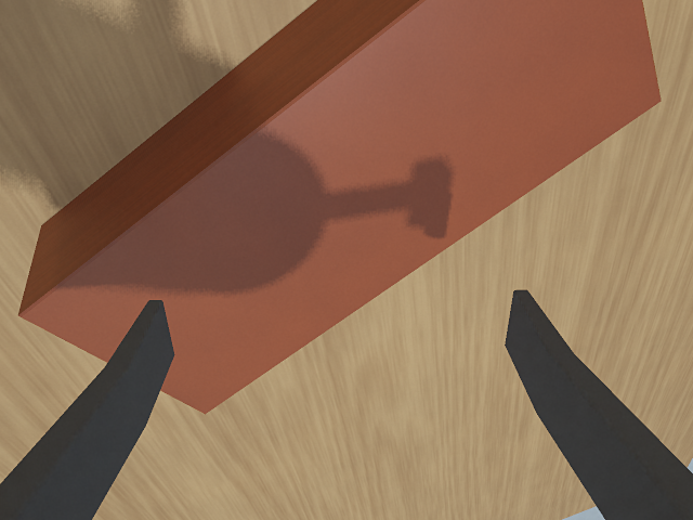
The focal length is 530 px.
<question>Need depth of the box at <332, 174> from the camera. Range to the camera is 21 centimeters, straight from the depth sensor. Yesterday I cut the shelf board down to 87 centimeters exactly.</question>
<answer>21 centimeters</answer>
